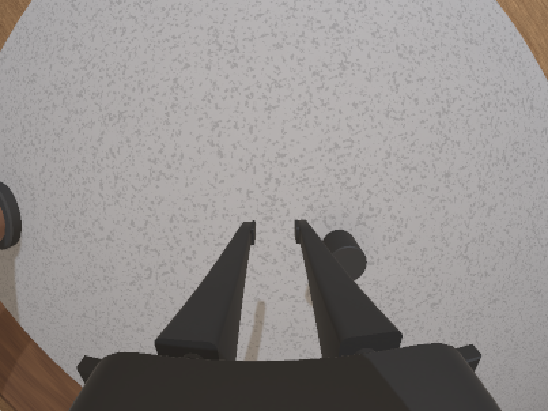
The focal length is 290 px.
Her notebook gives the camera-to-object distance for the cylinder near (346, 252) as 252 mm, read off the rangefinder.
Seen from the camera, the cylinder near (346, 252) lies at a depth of 252 mm.
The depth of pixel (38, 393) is 336 mm.
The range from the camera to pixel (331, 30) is 251 mm.
